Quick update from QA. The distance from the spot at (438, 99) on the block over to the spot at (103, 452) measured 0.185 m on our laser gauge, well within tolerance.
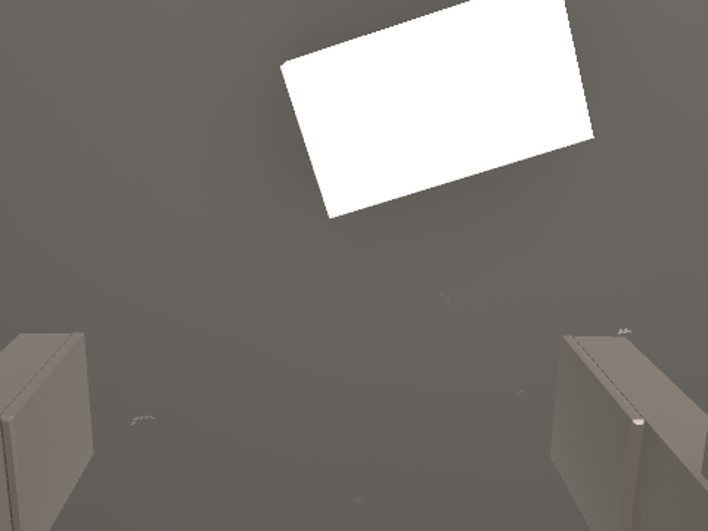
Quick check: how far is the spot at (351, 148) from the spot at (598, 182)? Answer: approx. 0.092 m
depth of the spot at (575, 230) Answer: approx. 0.281 m
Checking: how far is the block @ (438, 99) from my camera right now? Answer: approx. 0.237 m
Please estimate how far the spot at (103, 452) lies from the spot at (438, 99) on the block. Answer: 0.185 m
